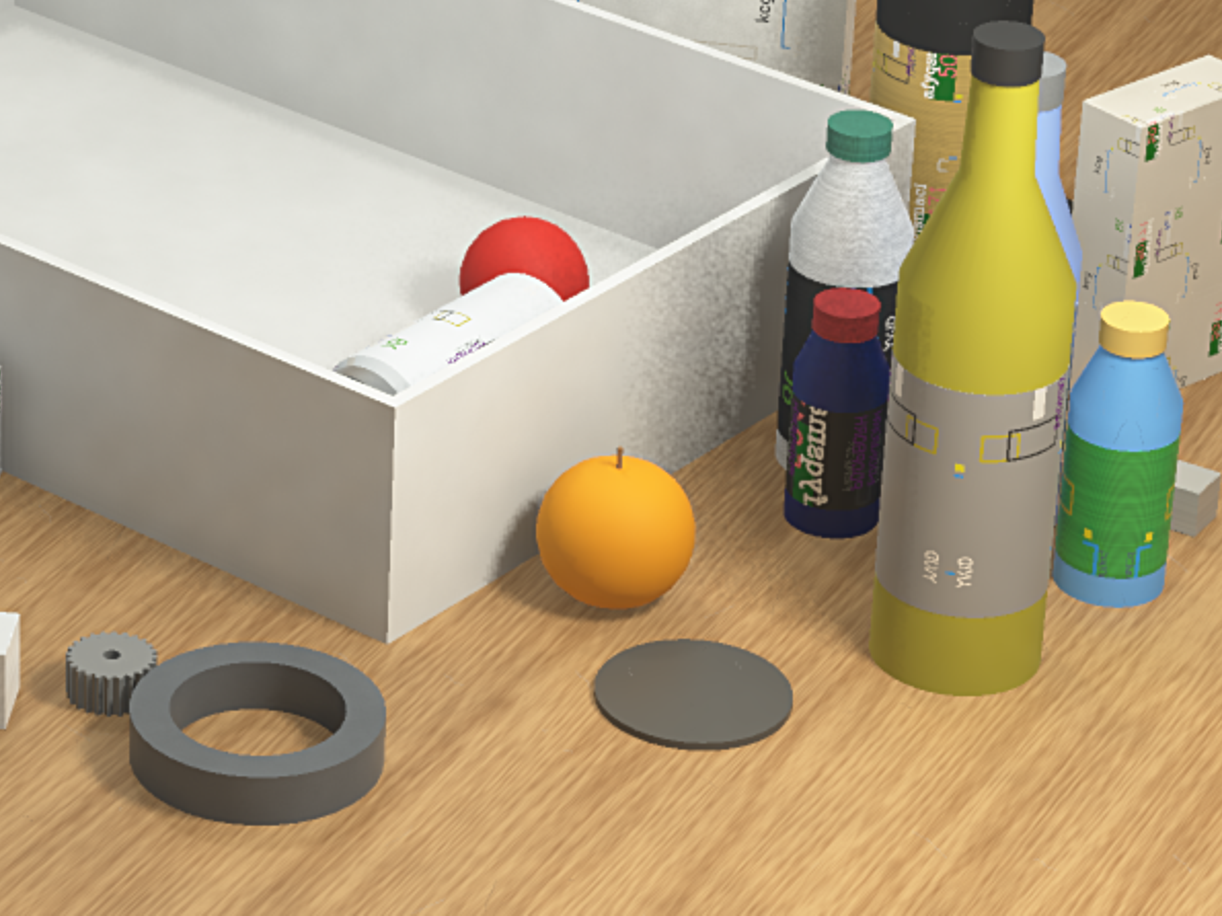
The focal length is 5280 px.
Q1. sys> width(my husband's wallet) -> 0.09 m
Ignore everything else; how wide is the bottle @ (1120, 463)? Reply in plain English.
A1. Close to 0.05 m.

